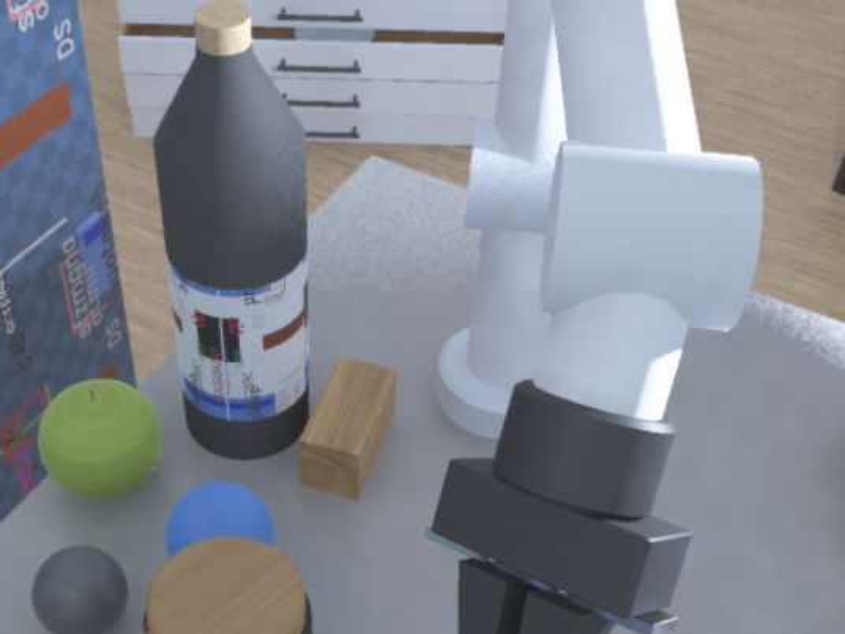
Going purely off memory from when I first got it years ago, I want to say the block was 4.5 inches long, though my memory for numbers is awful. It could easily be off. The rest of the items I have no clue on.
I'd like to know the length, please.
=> 3.7 inches
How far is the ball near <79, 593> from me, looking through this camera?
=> 27.3 inches
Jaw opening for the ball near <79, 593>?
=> 2.2 inches
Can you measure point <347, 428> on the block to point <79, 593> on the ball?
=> 8 inches
